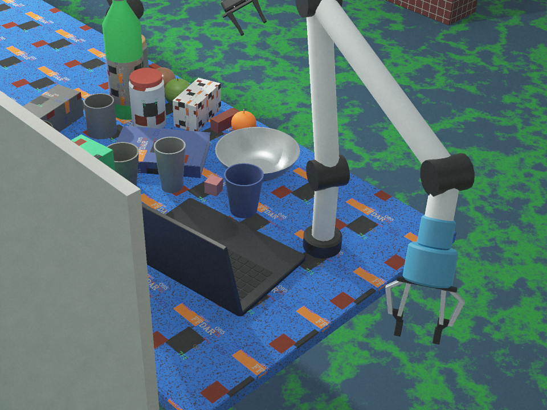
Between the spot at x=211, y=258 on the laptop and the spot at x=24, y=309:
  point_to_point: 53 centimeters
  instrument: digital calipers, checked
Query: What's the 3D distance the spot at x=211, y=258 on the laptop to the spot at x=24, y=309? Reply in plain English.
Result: I get 53 centimeters.
